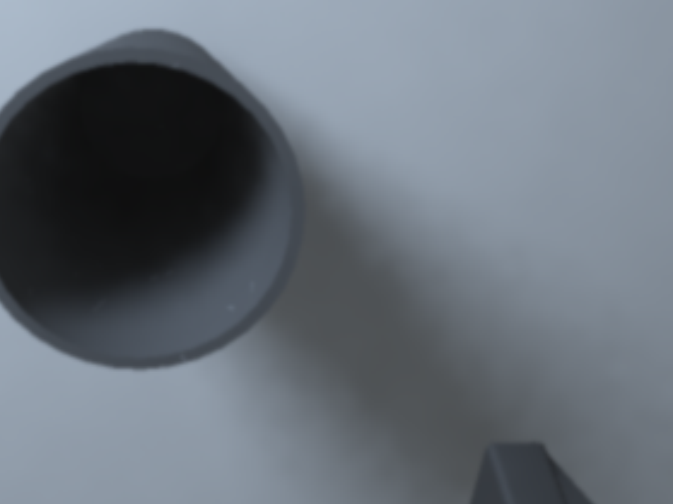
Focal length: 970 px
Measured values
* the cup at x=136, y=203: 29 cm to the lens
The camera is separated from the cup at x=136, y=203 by 29 cm.
